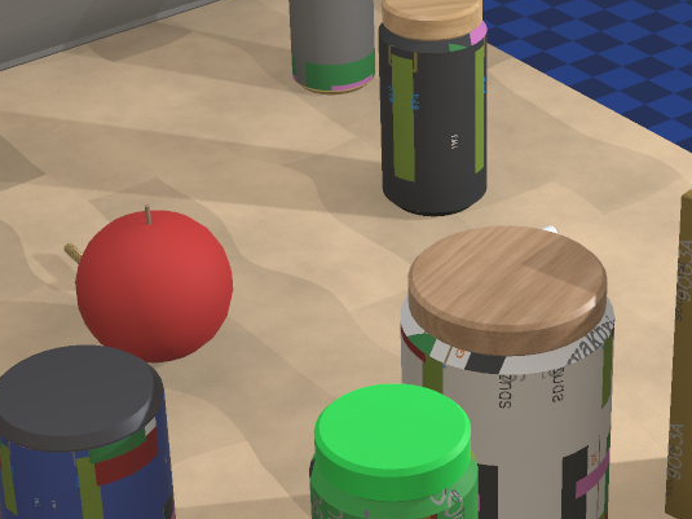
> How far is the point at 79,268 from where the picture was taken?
Approx. 1.073 m
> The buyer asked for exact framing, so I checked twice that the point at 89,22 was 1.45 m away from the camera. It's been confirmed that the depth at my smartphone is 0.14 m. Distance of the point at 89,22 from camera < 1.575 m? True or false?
True
